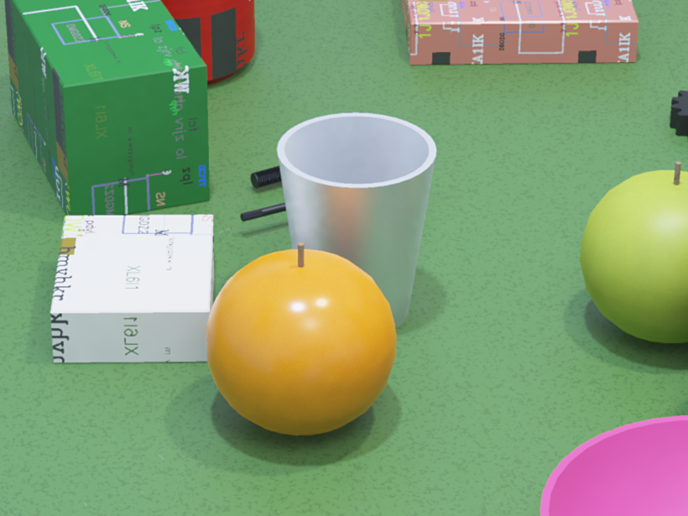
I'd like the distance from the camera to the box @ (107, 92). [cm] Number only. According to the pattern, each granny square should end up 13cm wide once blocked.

109.9

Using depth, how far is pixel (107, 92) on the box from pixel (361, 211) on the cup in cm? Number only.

16.1

